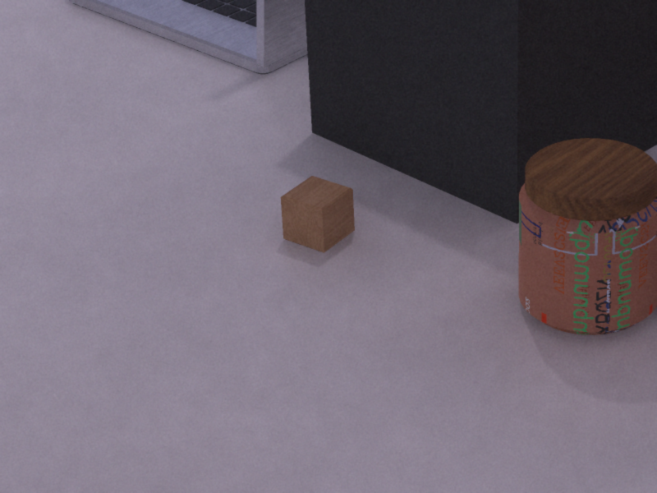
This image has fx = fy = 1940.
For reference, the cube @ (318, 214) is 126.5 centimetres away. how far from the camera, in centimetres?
126.5
